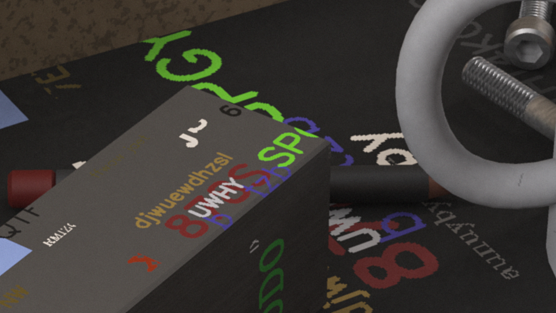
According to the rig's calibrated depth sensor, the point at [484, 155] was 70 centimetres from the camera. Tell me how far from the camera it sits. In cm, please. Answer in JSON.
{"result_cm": 70}
